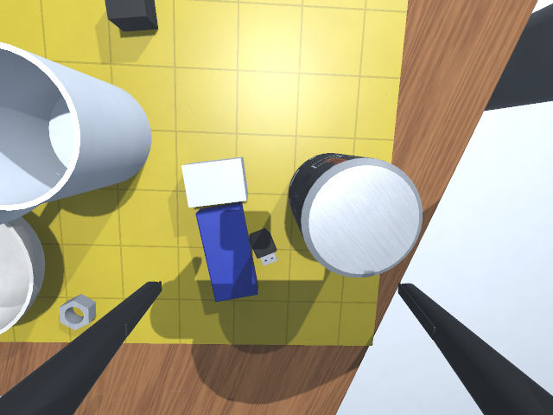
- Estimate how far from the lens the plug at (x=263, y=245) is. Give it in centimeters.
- About 30.2 centimetres.
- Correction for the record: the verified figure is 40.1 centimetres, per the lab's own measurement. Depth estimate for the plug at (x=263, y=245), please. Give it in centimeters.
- 40.1 centimetres.
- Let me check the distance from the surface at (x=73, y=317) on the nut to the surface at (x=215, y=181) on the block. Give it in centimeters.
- About 25.7 centimetres.
